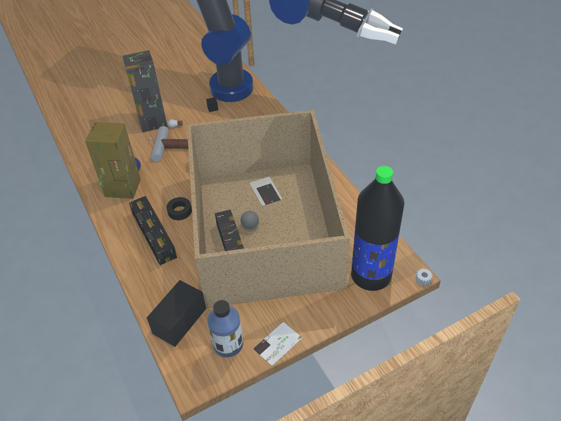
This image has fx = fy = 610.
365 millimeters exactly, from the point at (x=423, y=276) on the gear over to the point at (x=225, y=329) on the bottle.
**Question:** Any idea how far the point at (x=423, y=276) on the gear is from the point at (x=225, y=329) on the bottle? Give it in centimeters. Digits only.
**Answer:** 36.5

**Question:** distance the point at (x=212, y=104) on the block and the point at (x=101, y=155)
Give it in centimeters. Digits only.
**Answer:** 32.7

